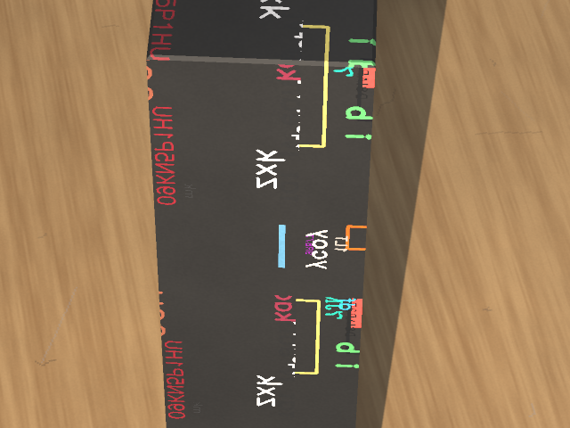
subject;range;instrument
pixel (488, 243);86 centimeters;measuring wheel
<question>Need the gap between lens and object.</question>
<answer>86 centimeters.</answer>
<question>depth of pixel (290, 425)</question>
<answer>62.8 centimeters.</answer>
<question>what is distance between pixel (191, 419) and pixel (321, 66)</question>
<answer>14.3 centimeters.</answer>
